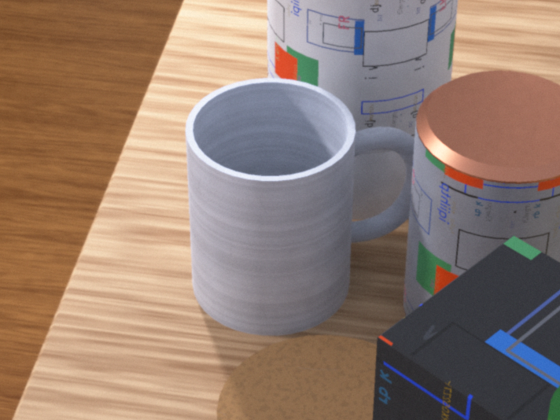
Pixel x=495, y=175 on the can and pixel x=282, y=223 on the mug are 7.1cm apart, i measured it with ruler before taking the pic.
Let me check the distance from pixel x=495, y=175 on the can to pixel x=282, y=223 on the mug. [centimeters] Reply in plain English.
It comes to 7.1cm.
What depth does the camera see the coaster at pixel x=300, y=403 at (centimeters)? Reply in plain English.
It's 50.4cm away.
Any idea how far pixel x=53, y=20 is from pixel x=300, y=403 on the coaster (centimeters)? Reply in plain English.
I get 107cm.
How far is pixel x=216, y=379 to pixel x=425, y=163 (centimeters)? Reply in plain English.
I get 9.9cm.
